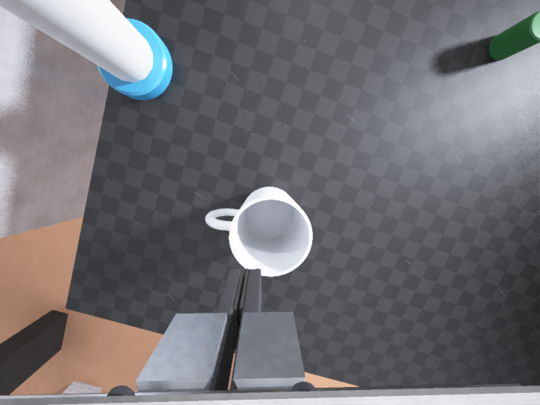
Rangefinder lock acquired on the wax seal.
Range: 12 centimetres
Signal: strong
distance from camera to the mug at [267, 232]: 31 centimetres.
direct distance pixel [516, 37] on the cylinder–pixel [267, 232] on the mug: 41 centimetres.
